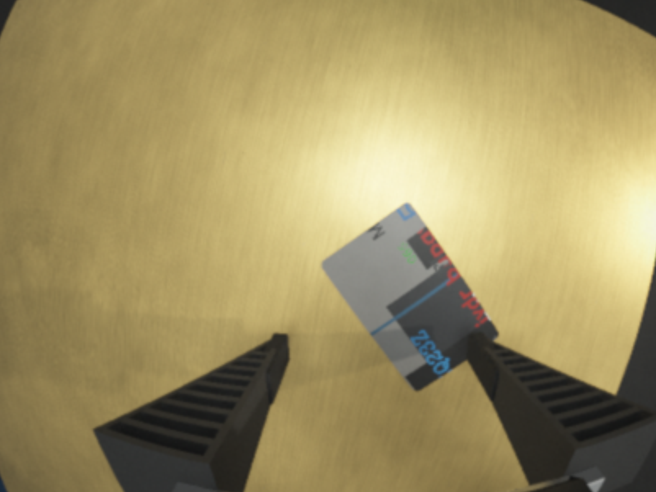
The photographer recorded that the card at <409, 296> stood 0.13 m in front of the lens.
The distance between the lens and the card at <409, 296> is 0.13 m.
